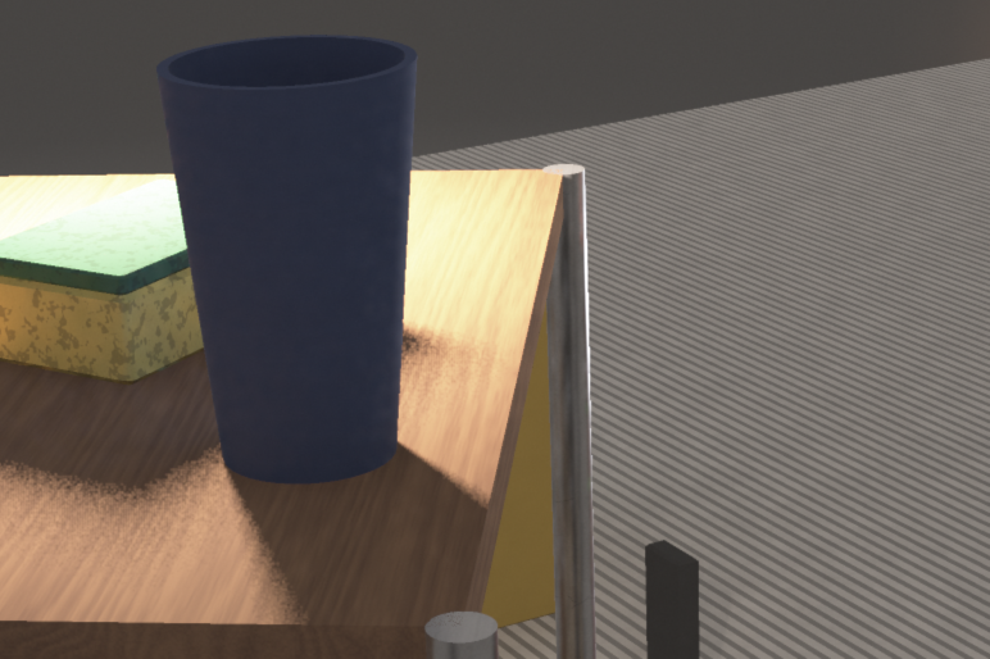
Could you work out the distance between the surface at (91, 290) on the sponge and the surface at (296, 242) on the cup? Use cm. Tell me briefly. Estimated: 12cm.
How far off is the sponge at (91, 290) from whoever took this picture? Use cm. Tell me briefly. The depth is 69cm.
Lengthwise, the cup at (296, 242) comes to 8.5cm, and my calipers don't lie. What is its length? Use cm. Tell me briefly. 8.5cm end to end.
